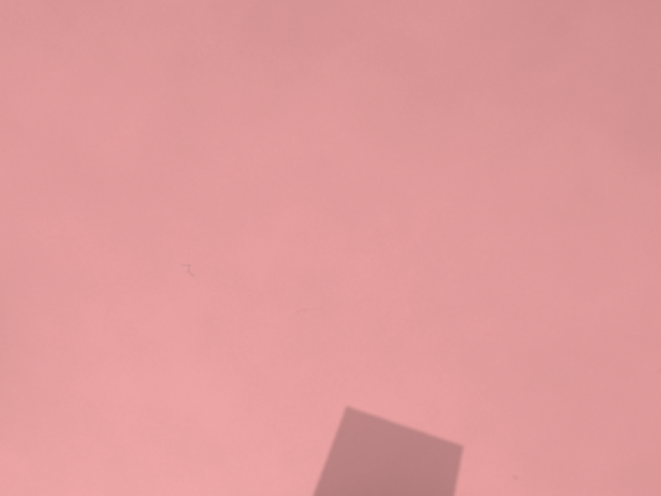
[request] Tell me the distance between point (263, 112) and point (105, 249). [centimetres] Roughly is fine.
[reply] 7
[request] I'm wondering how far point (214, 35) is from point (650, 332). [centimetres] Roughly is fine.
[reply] 18
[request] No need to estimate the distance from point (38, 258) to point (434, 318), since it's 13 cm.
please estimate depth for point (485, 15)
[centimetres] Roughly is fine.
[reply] 28
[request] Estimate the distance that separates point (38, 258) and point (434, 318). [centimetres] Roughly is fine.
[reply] 13
